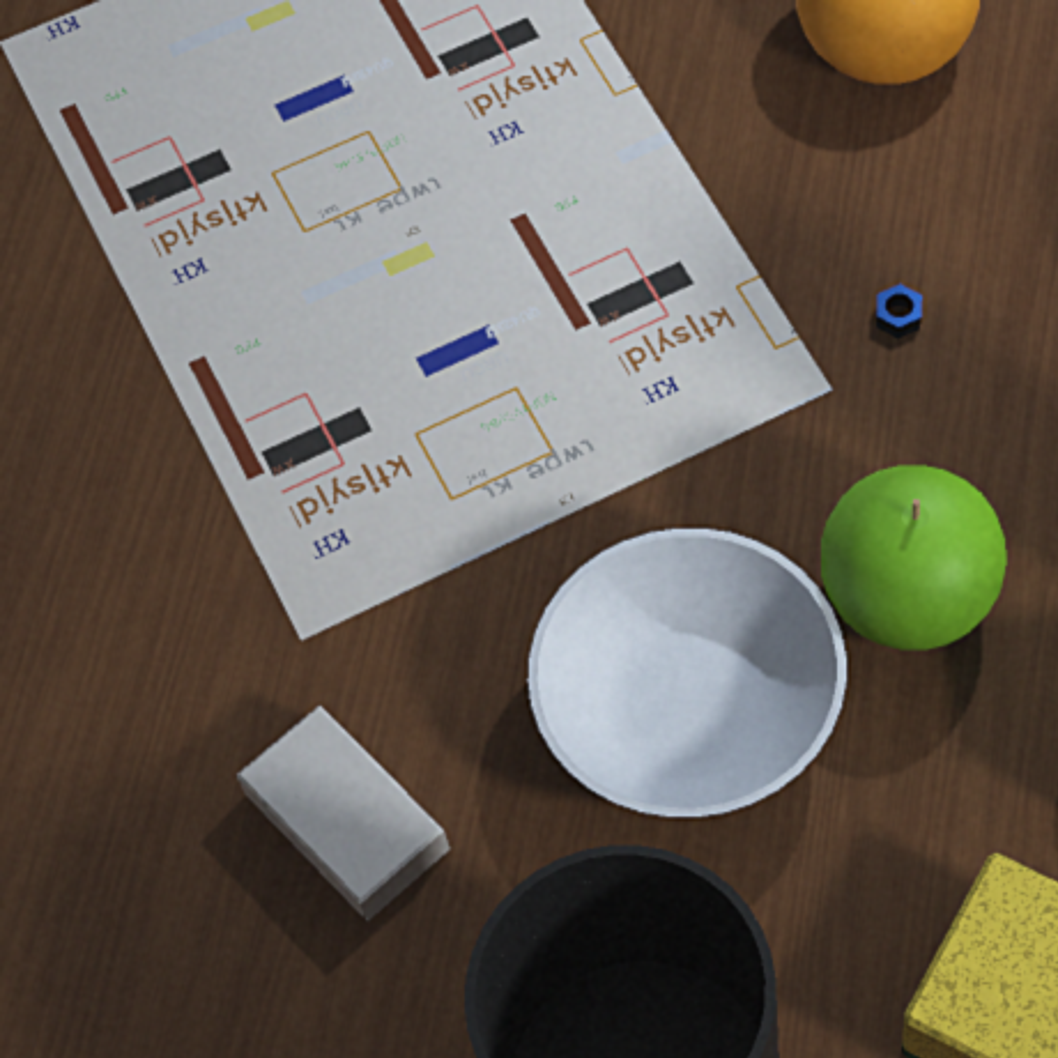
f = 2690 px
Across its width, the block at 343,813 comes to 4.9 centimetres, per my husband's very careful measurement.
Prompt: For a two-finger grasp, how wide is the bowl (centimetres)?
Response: The bowl measures 13.7 centimetres across.

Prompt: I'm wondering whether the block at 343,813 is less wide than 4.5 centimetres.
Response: No

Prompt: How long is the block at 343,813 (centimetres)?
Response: Along its longest axis, the block at 343,813 measures 8.6 centimetres.

